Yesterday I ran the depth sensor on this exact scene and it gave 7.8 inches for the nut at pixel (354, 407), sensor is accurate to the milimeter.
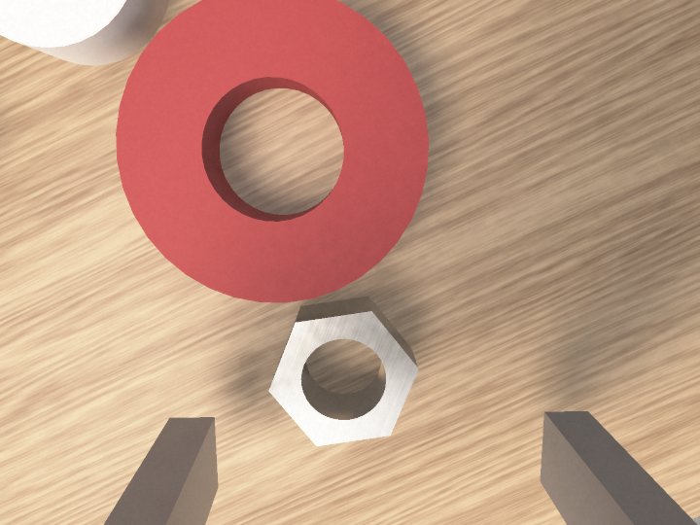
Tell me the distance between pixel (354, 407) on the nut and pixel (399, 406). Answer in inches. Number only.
0.7

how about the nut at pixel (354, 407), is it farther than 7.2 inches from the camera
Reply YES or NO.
YES

